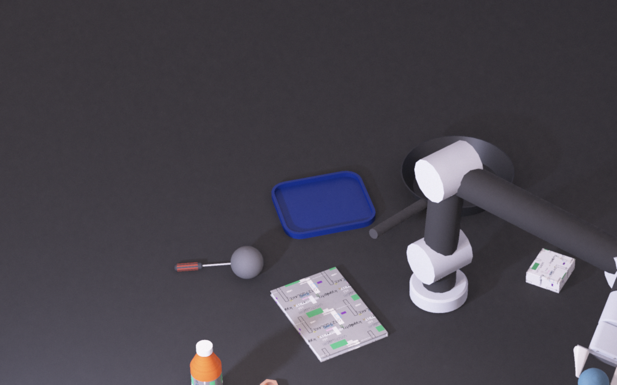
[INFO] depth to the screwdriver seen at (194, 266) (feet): 13.3
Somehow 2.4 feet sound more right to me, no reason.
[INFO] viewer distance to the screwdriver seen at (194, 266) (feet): 13.3
